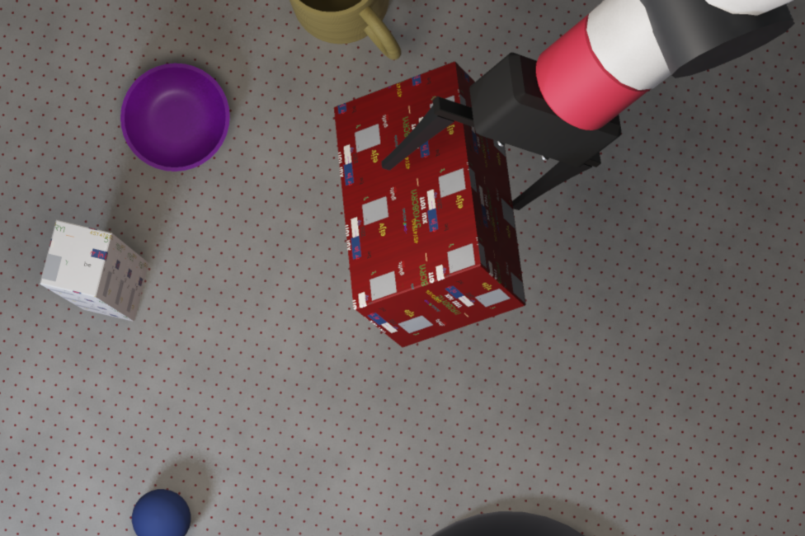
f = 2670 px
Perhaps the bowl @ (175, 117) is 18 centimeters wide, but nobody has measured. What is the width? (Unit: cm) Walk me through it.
Depth ≈ 197.3 cm
Edge pixels: (120, 117), (229, 117)
Size in the image = 229 − 120 = 109 px
True size = depth × size in the image ÷ focal length = 197.3 × 109 ÷ 2670 = 8.1 cm
